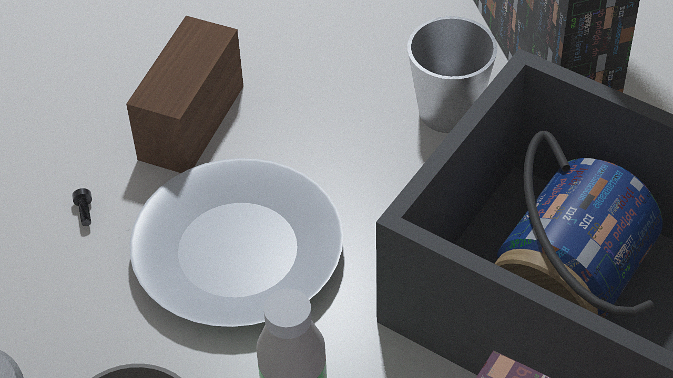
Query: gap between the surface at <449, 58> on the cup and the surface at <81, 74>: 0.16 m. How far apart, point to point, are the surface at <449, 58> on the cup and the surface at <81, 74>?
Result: 0.16 m.
